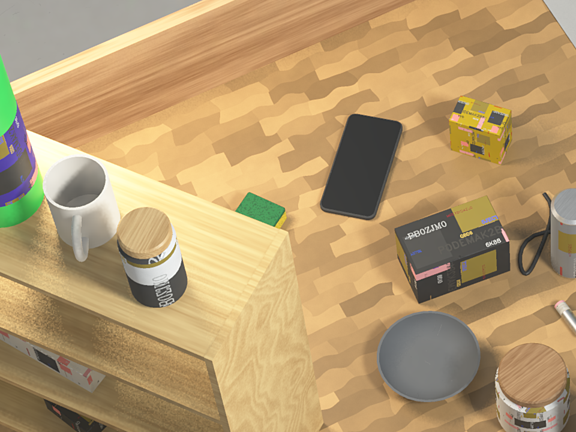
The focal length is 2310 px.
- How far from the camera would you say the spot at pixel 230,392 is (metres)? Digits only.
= 2.45
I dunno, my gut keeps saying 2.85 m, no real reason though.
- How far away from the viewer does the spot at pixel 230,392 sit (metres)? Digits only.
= 2.45
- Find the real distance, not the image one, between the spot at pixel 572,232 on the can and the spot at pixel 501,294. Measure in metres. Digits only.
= 0.14
